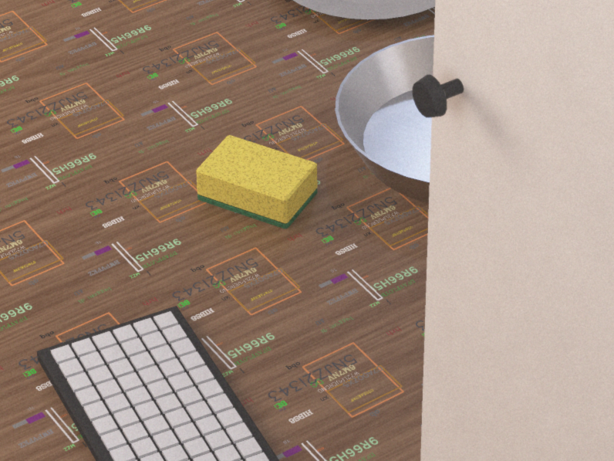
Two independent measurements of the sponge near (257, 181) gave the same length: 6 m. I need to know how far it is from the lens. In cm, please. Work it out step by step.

6 m can't be right, so I'll go by the picture.
Actual span ≈ 10.6 cm
Edges: (202, 163), (311, 199)
Apparent span = √((311 - 202)² + (199 - 163)²) = 115 px
Focal length ≈ 2260 px
Depth = focal length · actual span / apparent span = 2260 · 10.6 / 115 = 208.3 cm
